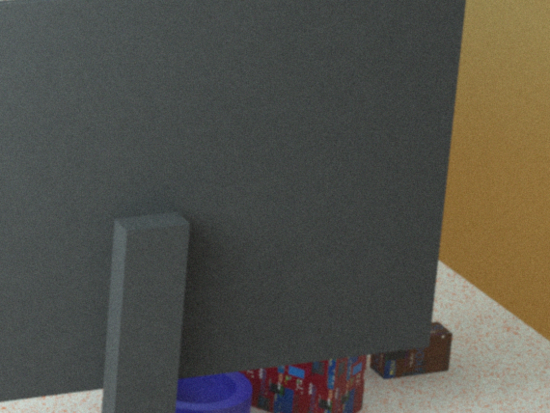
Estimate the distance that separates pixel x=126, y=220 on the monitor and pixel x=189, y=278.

About 0.09 m apart.

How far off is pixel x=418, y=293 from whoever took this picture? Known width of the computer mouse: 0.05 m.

The depth is 2.96 m.

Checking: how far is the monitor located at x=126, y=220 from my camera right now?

The depth is 2.8 m.

